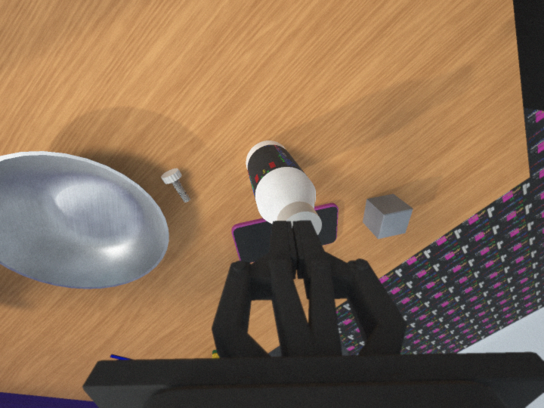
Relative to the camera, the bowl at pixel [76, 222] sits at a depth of 24.9cm.
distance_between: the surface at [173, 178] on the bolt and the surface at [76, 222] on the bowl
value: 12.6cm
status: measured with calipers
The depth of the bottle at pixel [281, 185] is 17.1cm.
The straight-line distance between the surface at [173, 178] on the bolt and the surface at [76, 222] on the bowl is 12.6cm.
